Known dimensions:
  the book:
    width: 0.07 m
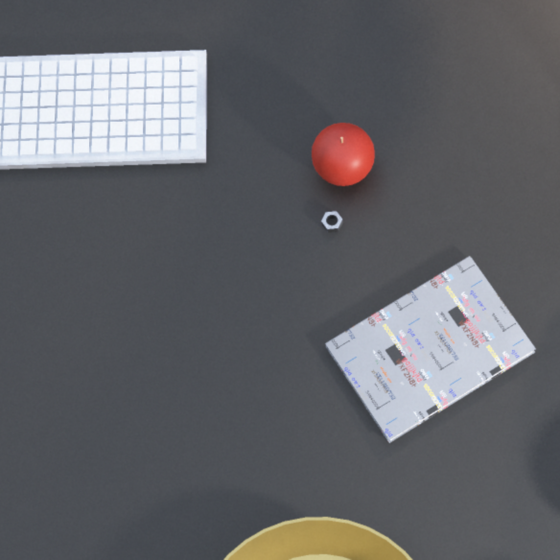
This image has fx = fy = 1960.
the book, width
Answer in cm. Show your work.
Physical size: about 7.0 cm (from the question)
So the width is 7.0 cm.
